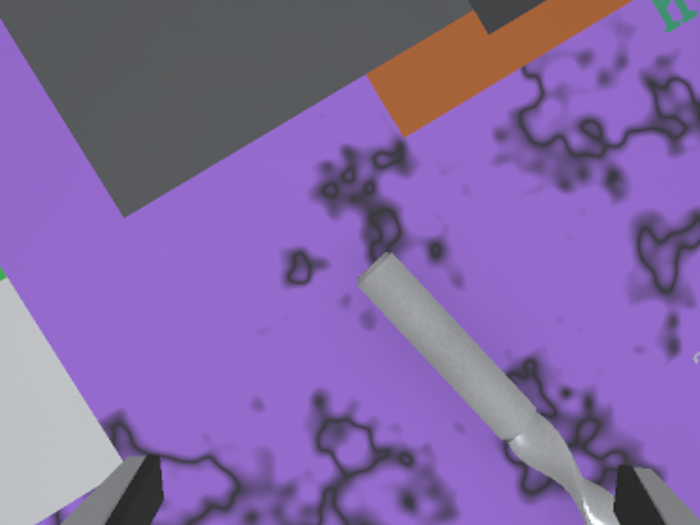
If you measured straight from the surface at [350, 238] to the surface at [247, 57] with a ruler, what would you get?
1.8 inches
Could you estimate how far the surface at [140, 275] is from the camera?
6.4 inches
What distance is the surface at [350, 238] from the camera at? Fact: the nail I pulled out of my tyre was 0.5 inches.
6.5 inches
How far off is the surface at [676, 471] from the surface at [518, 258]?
2.4 inches
